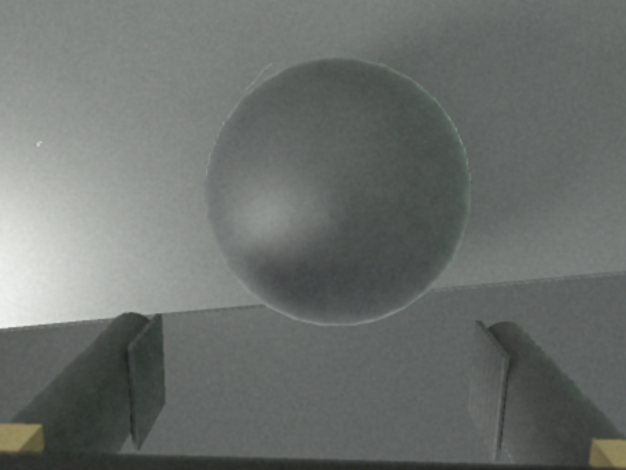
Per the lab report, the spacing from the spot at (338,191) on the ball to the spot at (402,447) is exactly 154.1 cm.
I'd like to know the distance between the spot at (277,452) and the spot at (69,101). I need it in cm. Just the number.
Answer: 148.6
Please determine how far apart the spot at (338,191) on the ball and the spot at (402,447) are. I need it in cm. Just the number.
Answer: 154.1
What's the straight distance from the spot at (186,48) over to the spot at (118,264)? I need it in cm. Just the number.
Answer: 9.6
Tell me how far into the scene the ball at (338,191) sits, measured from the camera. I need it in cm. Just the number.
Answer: 15.1
